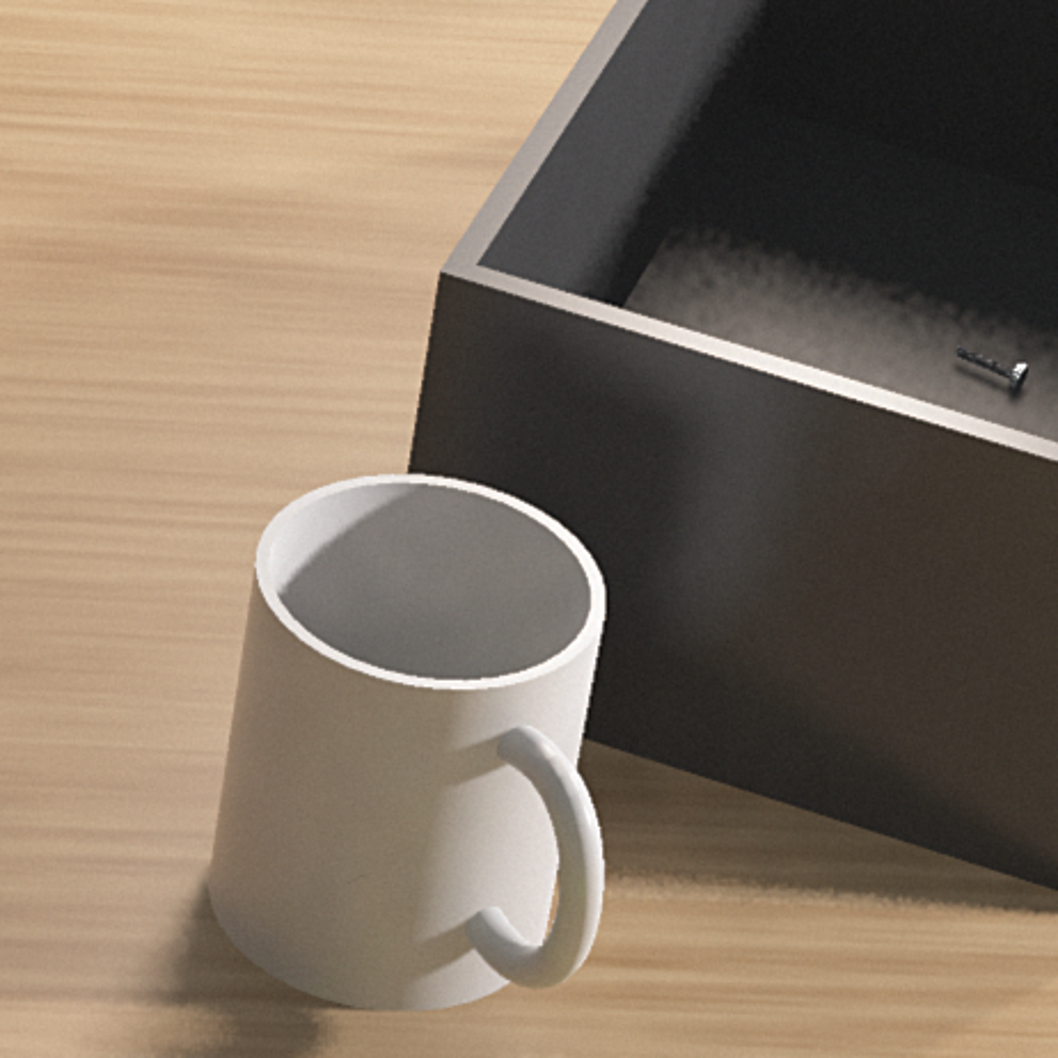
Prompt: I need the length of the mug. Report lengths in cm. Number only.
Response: 12

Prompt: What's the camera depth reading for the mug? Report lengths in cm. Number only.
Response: 156

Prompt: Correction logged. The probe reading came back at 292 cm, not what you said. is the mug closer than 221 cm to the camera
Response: nope

